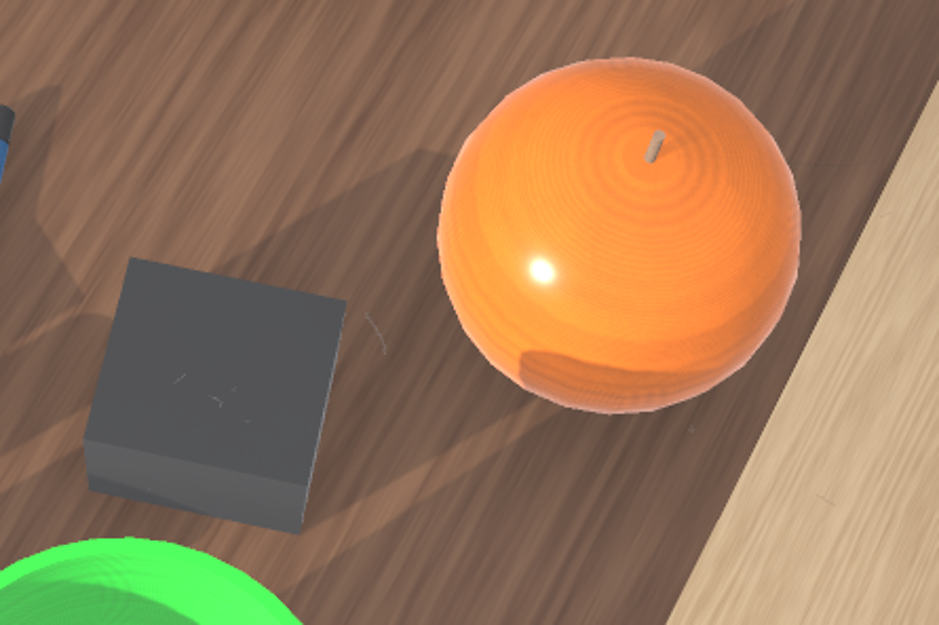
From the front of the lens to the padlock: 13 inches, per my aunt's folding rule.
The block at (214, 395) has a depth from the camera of 19 inches.
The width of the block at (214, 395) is 2 inches.
